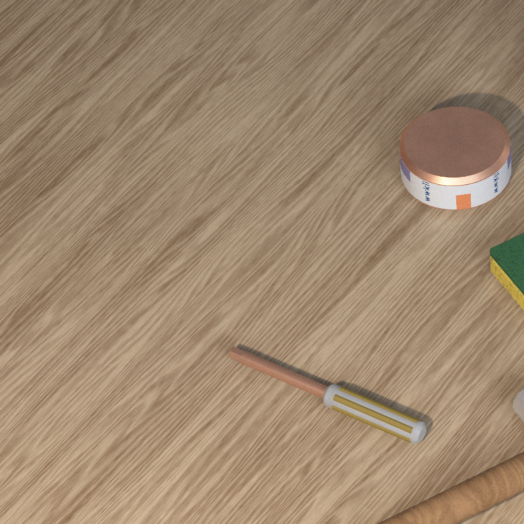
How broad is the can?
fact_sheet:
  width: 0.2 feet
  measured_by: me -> 0.2 feet.
